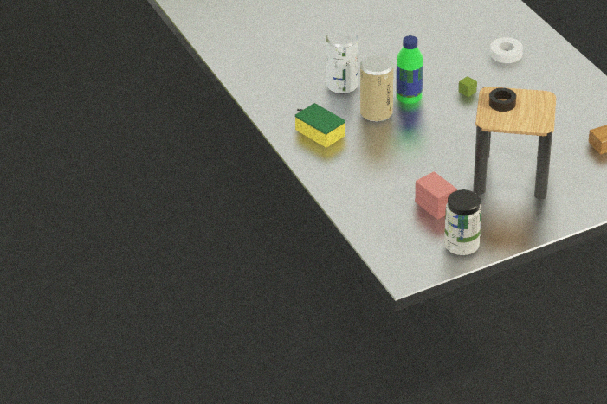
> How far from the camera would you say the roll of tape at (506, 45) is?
approximately 348 centimeters
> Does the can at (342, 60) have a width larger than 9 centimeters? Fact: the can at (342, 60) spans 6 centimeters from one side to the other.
no
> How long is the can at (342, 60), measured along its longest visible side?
approximately 12 centimeters
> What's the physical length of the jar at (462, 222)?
approximately 11 centimeters
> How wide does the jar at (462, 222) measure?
approximately 6 centimeters
